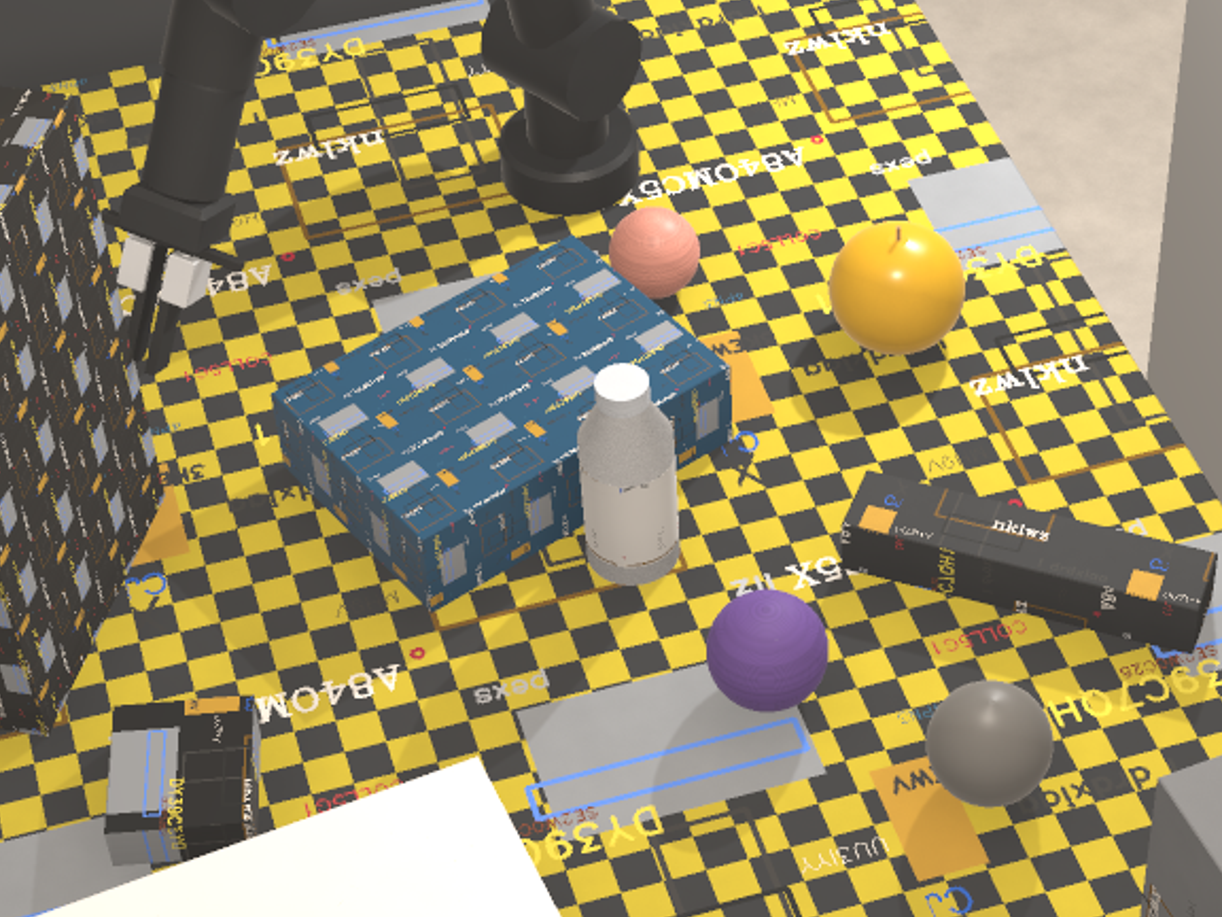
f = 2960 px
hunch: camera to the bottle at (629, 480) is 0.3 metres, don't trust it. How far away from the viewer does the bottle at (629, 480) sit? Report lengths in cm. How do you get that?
True size ≈ 5.2 cm
Edges: (582, 477), (675, 471)
Size in the image = √((675 - 582)² + (477 - 471)²) = 93 px
Depth = focal length · true size / size in the image = 2960 · 5.2 / 93 = 165.5 cm
